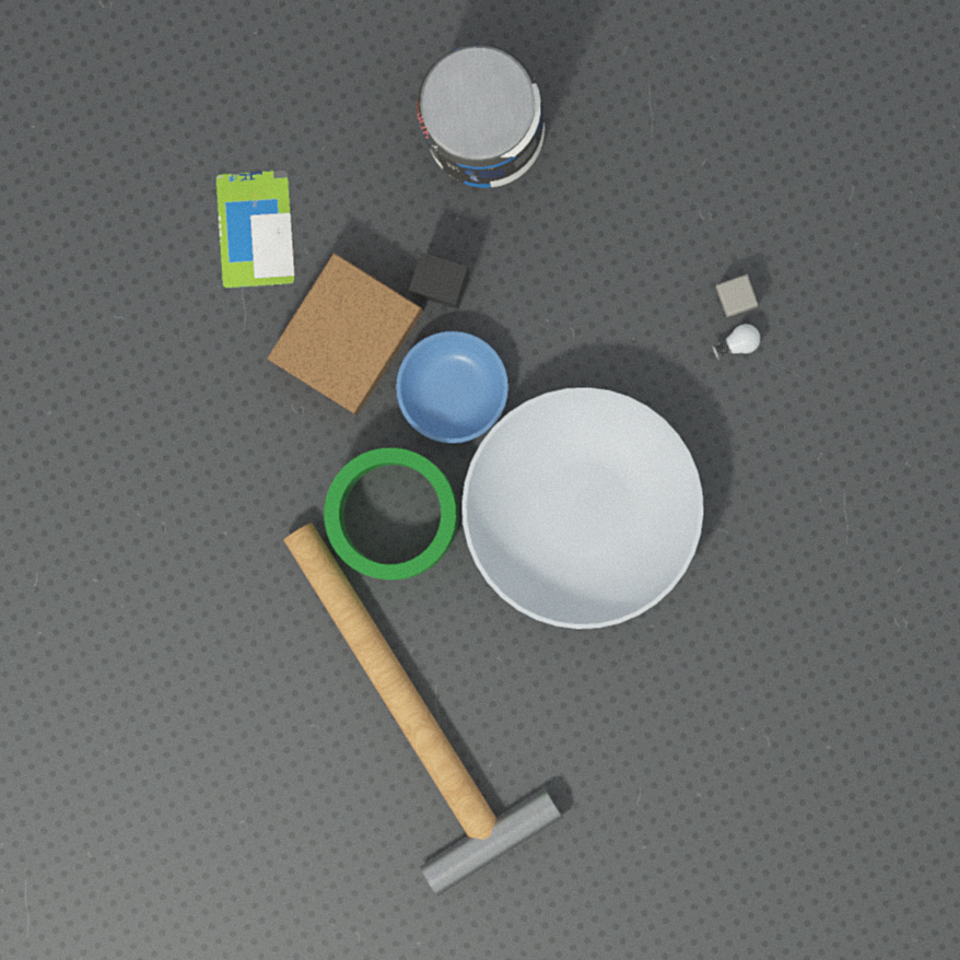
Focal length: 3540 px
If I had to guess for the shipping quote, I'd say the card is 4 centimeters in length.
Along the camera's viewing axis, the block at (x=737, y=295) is 266 centimeters out.
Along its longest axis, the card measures 8 centimeters.
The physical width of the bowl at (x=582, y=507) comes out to 18 centimeters.
